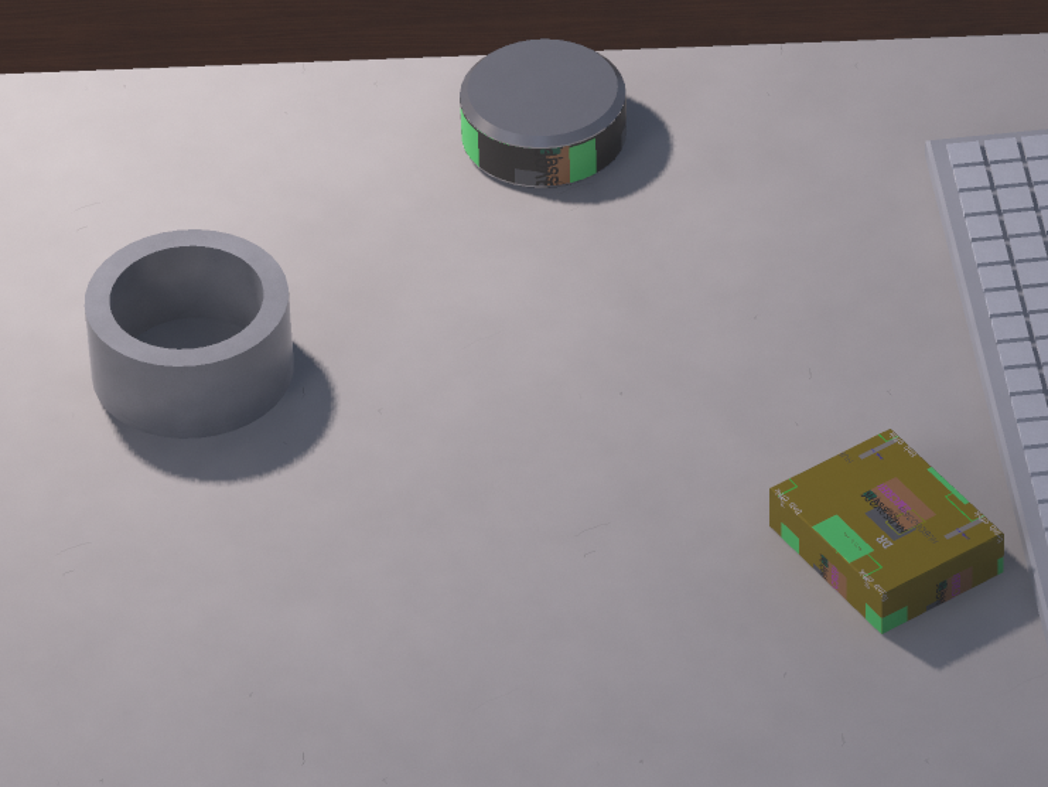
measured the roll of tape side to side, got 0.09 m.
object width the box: 0.09 m
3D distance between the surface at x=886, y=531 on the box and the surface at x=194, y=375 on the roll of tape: 0.32 m
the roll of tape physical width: 0.09 m
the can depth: 2.91 m
